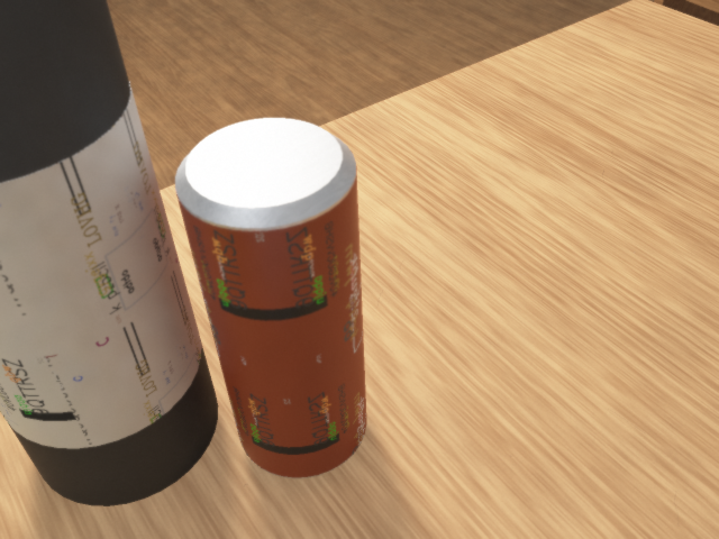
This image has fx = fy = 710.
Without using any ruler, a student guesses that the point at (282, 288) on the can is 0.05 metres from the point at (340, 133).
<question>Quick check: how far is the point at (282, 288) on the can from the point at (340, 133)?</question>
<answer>0.275 metres.</answer>
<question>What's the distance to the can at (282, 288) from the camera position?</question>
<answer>0.203 metres.</answer>
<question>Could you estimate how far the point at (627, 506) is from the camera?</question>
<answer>0.265 metres.</answer>
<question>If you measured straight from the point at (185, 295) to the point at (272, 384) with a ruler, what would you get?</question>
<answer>0.049 metres.</answer>
